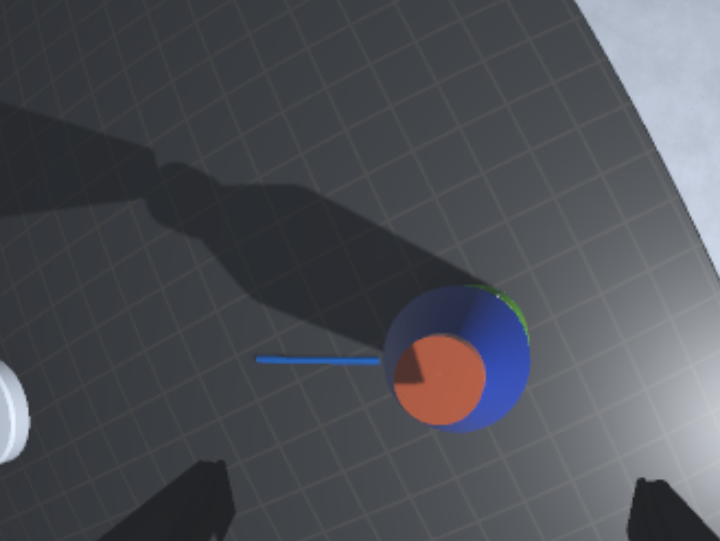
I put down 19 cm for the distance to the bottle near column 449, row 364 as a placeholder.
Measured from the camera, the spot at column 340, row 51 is 43 cm away.
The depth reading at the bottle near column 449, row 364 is 21 cm.
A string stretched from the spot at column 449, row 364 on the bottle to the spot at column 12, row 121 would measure 46 cm.
